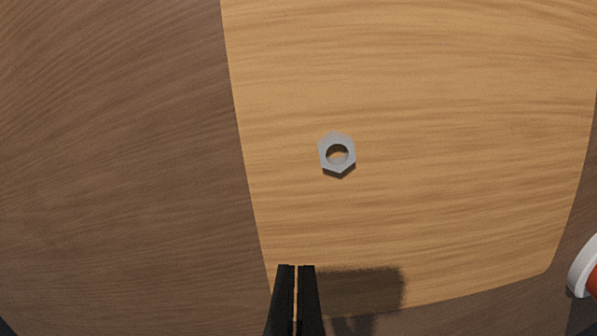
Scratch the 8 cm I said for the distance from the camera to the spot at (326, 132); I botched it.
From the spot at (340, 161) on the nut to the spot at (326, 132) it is 2 cm.
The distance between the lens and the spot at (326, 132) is 17 cm.
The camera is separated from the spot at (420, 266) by 21 cm.
